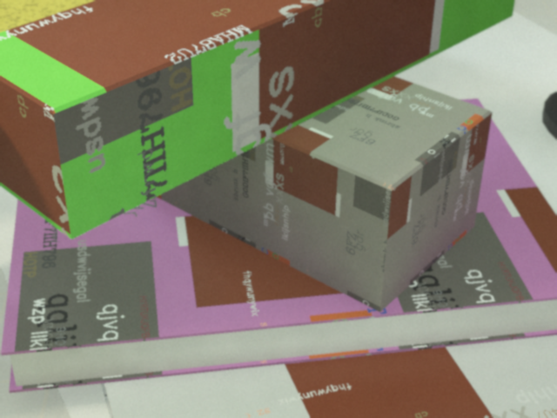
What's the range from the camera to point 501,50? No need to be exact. 49cm.
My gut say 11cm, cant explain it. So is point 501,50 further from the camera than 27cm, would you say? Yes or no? Yes.
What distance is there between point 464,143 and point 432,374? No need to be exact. 7cm.
